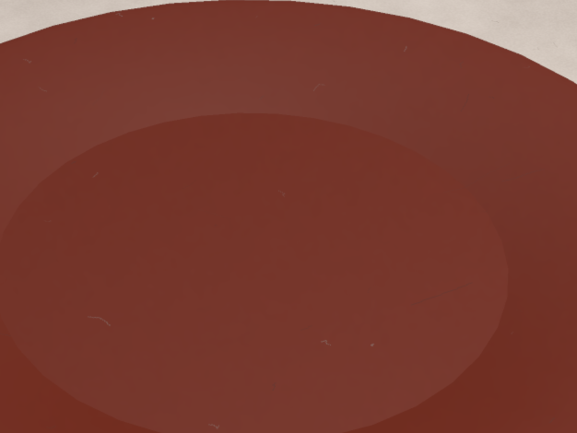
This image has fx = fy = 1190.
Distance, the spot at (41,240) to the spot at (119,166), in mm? 40
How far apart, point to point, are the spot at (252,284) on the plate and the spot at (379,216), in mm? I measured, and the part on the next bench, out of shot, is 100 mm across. 46
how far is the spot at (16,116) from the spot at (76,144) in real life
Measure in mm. 20
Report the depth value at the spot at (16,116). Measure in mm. 360
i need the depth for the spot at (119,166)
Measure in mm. 353
